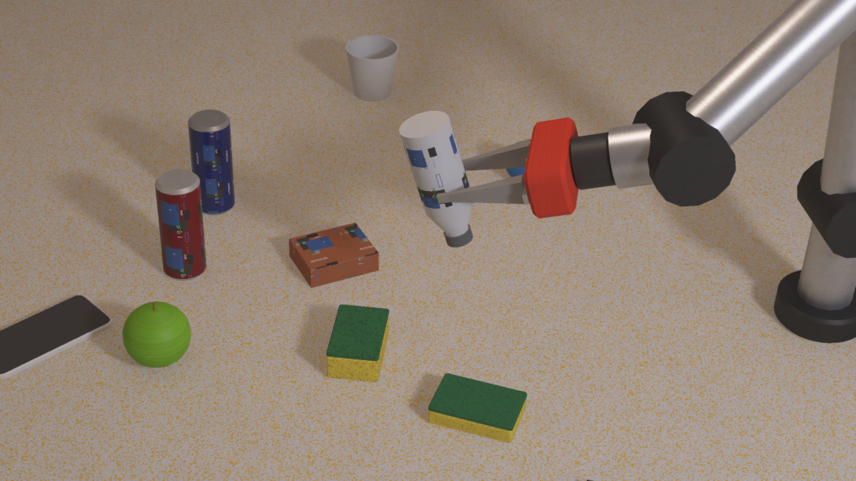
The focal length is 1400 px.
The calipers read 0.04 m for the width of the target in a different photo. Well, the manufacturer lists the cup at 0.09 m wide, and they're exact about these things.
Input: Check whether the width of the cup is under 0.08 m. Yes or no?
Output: No.
